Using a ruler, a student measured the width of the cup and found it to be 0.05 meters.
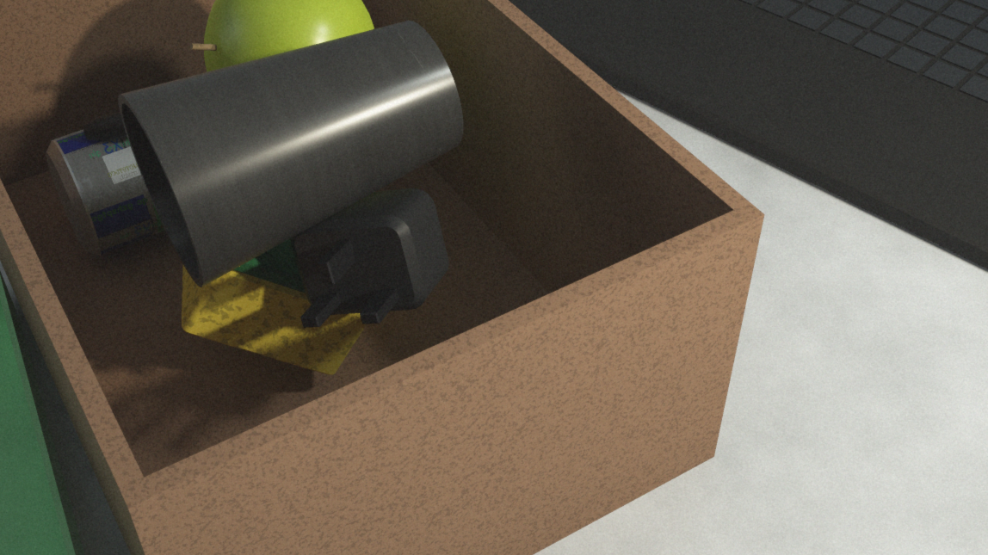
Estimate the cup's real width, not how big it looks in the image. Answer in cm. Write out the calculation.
True span = 5.0 cm (your figure)
No estimate is needed, so the answer is 5.0 cm.
